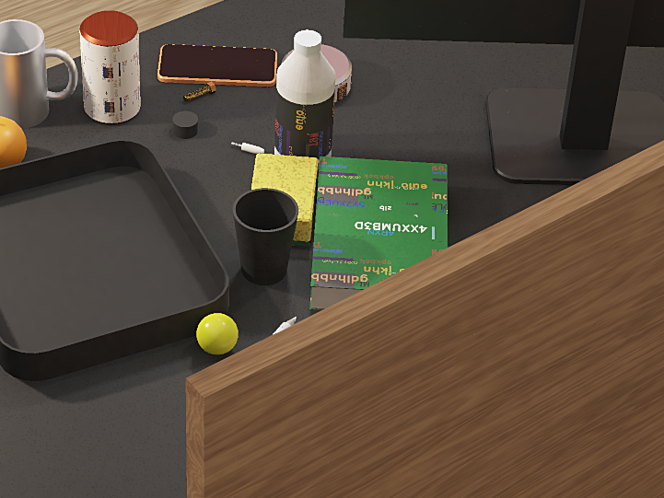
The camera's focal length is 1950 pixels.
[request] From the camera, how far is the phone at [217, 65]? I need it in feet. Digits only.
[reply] 7.8
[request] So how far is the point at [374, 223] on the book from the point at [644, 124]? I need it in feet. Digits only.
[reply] 1.3
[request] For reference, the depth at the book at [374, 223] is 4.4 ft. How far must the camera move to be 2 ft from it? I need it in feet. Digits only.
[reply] 2.4
